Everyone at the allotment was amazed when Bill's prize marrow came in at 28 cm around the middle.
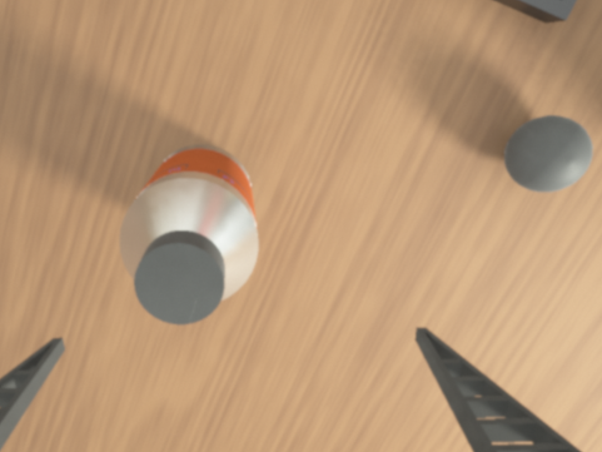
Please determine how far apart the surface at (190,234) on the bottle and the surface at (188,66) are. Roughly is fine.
~12 cm
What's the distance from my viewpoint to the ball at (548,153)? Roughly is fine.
~25 cm
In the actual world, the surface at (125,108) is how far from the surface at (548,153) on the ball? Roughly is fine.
~22 cm
